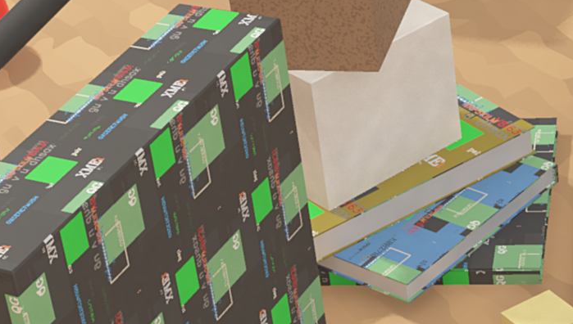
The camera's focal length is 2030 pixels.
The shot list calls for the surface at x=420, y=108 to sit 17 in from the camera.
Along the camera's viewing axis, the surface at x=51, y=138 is 30.6 in out.
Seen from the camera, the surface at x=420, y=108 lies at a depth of 45.3 in.
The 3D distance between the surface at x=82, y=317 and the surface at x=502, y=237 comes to 17.6 in.
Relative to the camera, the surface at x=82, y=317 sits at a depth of 29.3 in.
